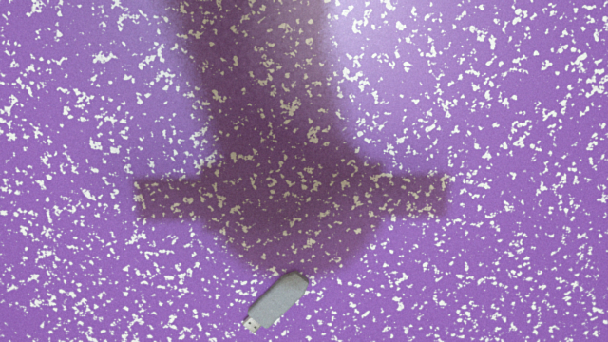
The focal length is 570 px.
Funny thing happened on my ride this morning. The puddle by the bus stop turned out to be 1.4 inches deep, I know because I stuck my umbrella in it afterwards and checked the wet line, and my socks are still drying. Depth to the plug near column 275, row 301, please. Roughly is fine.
Maybe 11 inches.
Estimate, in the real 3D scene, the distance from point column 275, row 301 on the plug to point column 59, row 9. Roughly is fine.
Estimated: 6 inches.
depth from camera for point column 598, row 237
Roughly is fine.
Point column 598, row 237 sits about 11 inches away.
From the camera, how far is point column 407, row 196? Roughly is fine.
Its depth is about 10 inches.
